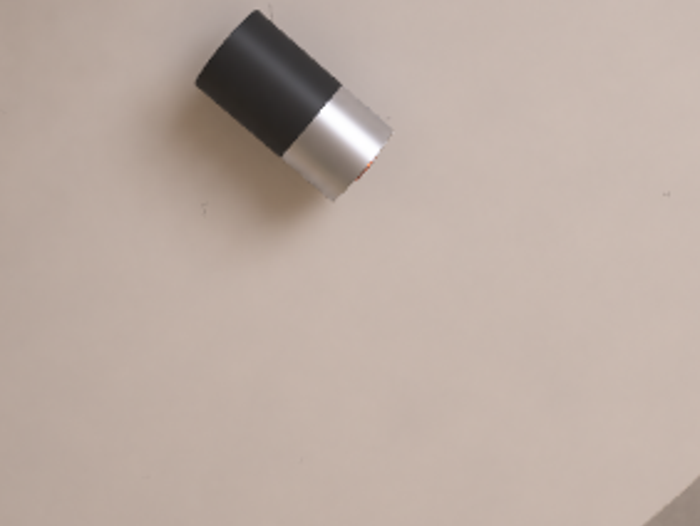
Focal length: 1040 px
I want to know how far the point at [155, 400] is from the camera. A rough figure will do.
41 cm
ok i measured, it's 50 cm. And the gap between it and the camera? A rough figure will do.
50 cm
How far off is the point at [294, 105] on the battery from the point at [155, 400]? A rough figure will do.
17 cm
